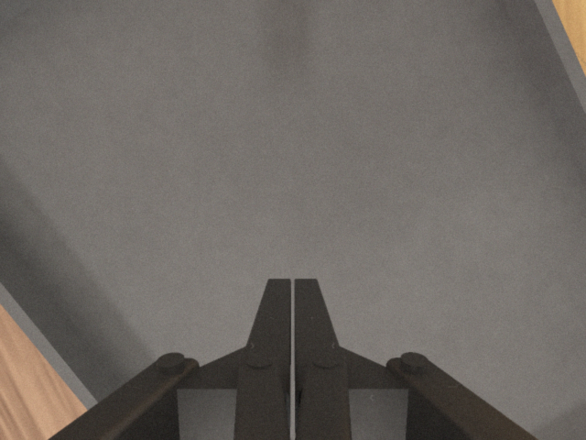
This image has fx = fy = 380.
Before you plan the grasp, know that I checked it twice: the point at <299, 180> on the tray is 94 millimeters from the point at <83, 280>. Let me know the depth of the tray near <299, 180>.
Seen from the camera, the tray near <299, 180> lies at a depth of 148 millimeters.
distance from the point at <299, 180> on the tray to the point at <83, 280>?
Measured point to point, the point at <299, 180> on the tray and the point at <83, 280> are 94 millimeters apart.
